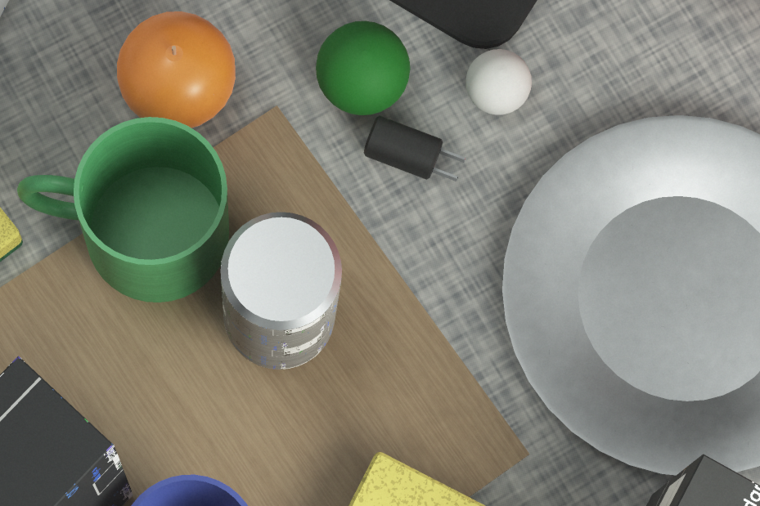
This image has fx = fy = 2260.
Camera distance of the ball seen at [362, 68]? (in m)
around 1.33 m

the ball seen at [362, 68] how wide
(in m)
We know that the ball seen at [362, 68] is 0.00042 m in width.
That 0.00042 m doesn't fit this picture. I'd estimate 0.05 m.

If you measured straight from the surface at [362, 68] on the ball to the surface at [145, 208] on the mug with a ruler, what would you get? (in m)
around 0.16 m

